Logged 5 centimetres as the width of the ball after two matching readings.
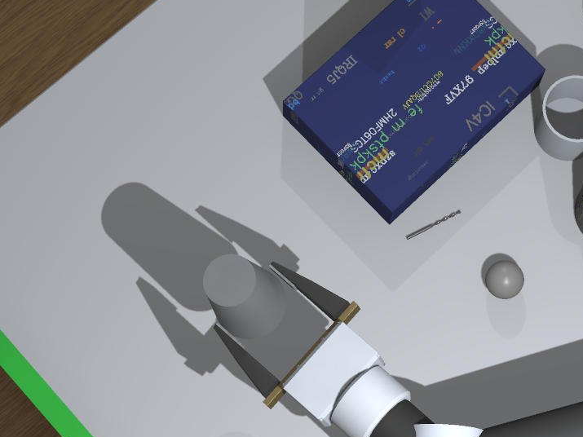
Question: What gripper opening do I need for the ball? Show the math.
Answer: Actual size = 5.0 cm (as stated)
No estimate is needed, so the answer is 5.0 cm.
